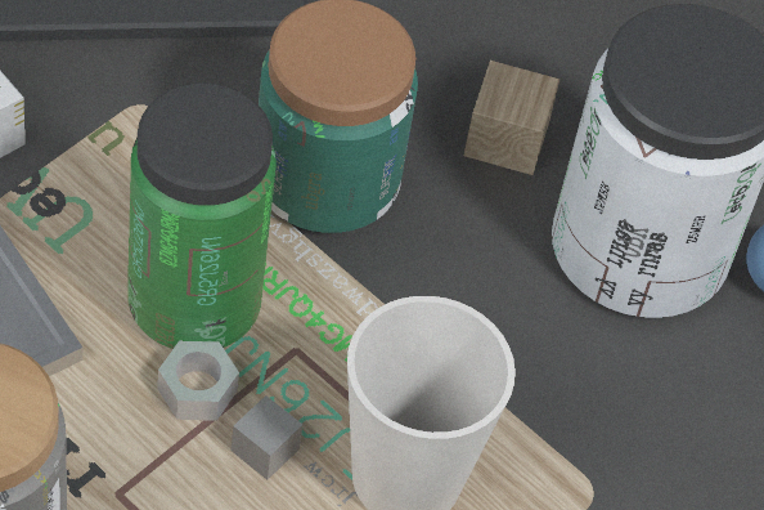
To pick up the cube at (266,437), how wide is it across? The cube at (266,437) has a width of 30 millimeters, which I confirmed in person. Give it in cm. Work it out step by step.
True size = 3.0 cm (your figure)
There's nothing to calculate: the width is 3.0 cm.
